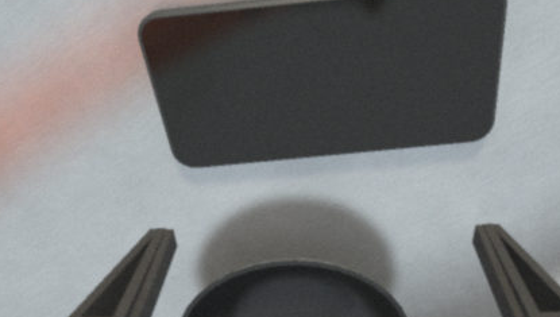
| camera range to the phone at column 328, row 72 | 211 mm. |
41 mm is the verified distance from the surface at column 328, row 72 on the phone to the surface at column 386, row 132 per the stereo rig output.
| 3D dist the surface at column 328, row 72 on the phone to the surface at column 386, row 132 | 41 mm. |
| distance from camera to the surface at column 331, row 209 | 258 mm. |
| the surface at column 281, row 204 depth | 257 mm. |
